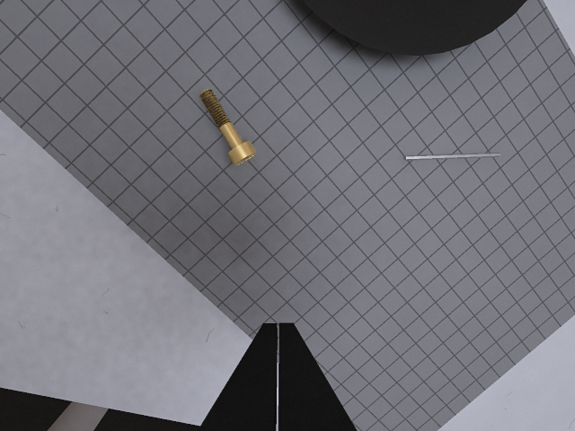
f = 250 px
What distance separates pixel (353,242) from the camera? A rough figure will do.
Around 20 centimetres

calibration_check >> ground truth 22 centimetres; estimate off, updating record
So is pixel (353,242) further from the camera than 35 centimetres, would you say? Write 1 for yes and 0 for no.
0

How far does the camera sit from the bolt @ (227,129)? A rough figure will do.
Around 18 centimetres

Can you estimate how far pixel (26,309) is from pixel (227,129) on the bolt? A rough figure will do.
Around 23 centimetres

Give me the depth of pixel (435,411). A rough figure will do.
Around 26 centimetres

